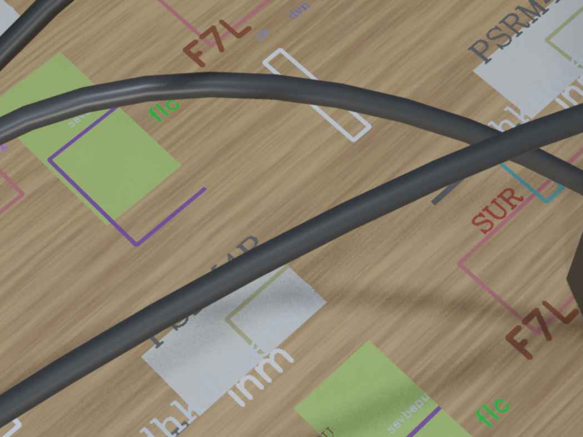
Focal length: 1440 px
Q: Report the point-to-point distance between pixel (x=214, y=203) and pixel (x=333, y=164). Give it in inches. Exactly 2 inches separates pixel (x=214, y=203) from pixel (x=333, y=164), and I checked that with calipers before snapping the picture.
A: 2 inches
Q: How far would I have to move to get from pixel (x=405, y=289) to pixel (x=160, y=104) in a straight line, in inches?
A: 5.1 inches
